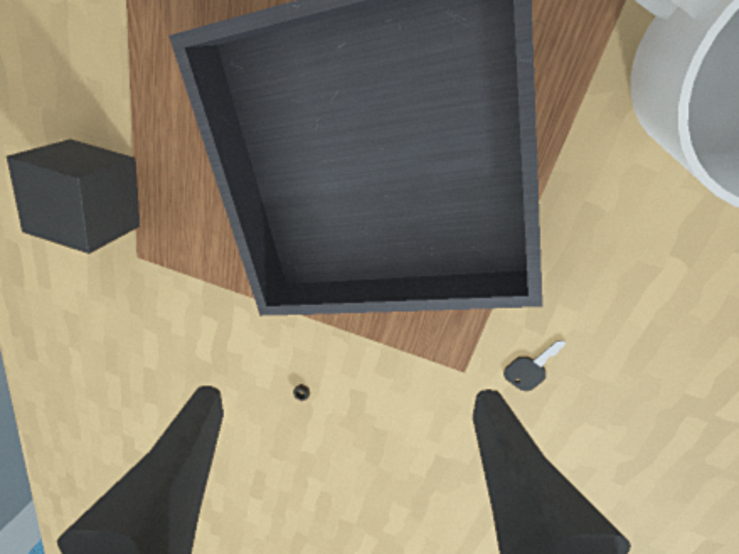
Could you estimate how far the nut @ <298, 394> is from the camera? Roughly 42.1 cm
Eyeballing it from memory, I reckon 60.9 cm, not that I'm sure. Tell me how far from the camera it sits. Roughly 42.1 cm
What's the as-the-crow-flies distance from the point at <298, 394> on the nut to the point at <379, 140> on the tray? Roughly 23 cm
